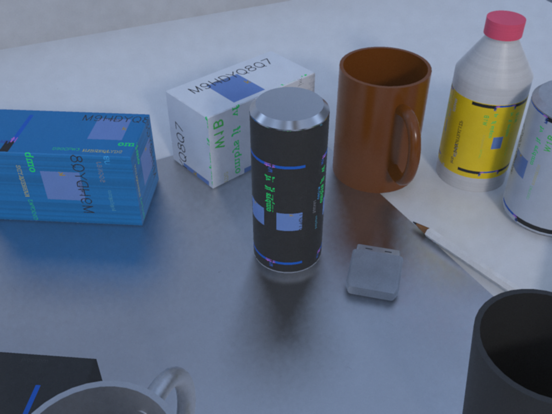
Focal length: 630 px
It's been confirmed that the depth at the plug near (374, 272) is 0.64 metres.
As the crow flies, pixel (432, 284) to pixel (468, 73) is 0.238 metres.
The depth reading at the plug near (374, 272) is 0.64 metres.
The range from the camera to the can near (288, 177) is 0.573 metres.
